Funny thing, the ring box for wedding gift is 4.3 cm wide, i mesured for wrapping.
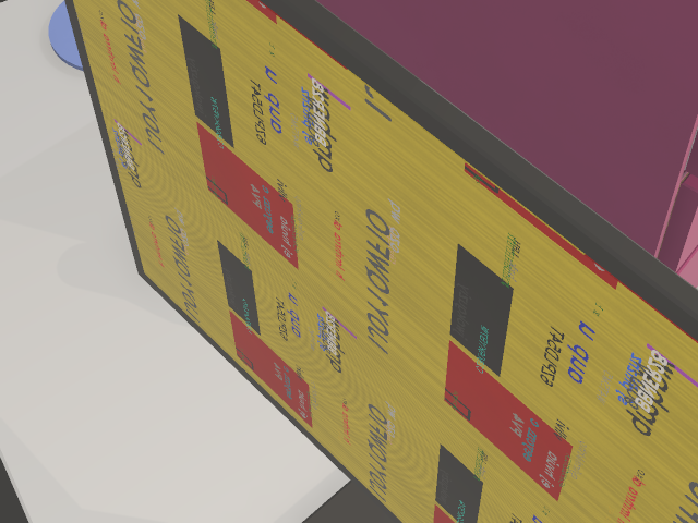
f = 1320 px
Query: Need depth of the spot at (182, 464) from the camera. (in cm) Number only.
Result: 77.2
